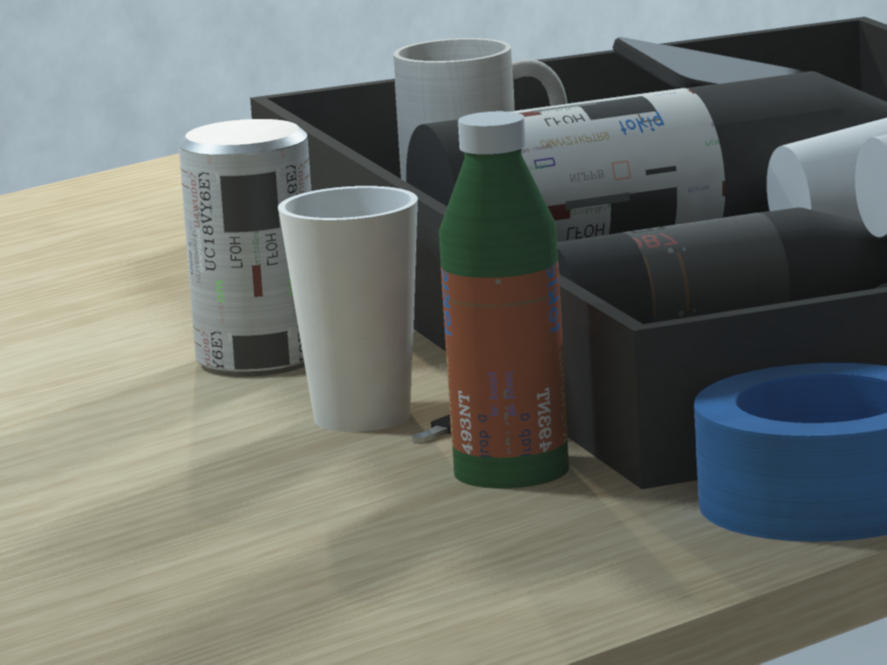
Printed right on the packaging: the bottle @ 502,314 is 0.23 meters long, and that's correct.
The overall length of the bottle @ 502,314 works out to 0.23 meters.
